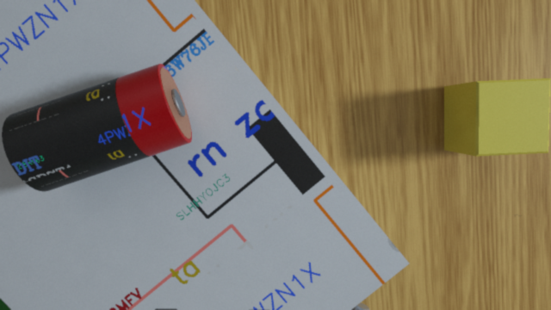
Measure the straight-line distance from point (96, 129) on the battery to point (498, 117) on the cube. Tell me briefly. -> About 157 mm, straight-line.
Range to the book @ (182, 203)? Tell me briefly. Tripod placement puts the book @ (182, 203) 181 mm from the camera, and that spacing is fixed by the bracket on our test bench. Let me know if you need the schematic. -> That's 181 mm.
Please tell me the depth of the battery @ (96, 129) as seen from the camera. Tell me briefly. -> It's 144 mm away.
